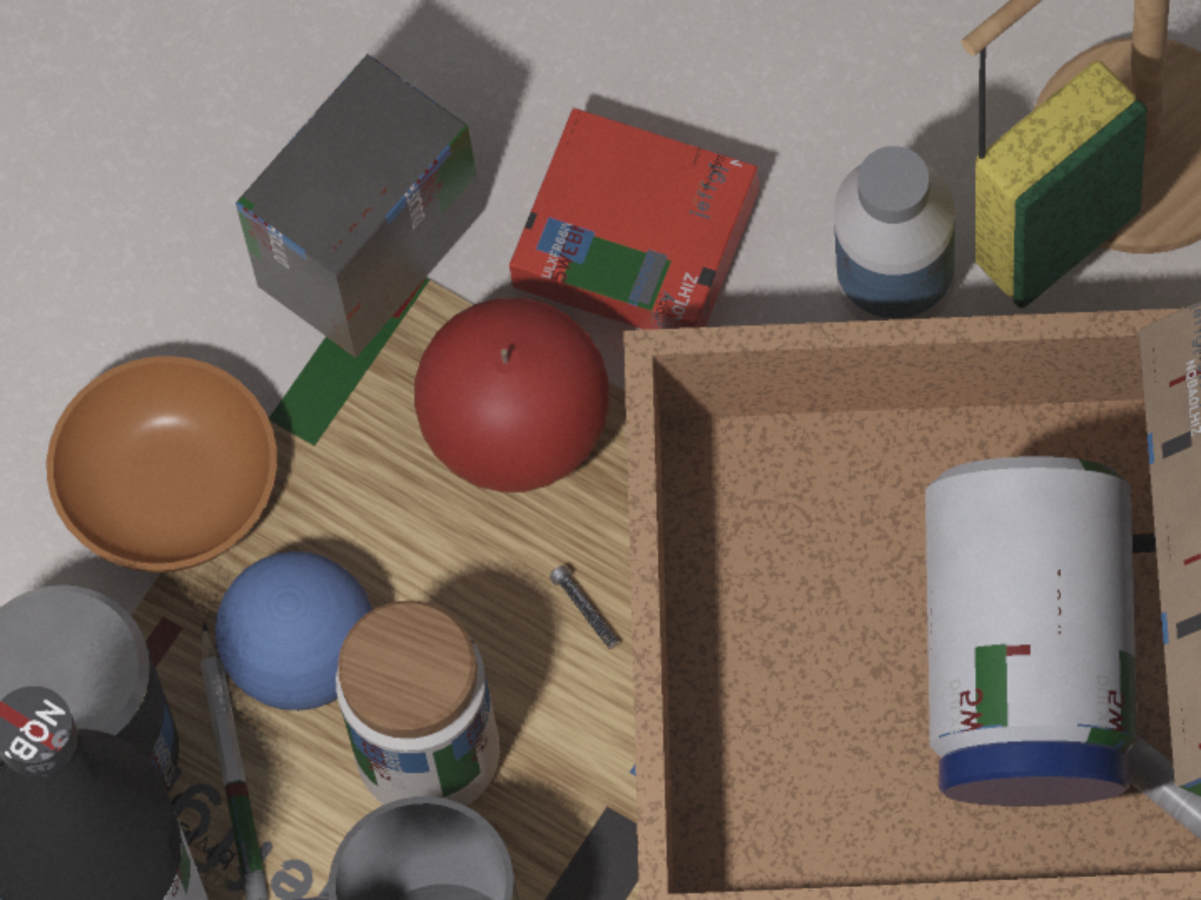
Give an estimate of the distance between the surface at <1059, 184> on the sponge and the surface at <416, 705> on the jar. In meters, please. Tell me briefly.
Just about 0.34 m.
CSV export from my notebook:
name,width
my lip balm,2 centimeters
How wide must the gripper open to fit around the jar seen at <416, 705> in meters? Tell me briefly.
Close to 0.06 m.
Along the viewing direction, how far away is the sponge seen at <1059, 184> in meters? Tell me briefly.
Roughly 2.59 m from the viewpoint.
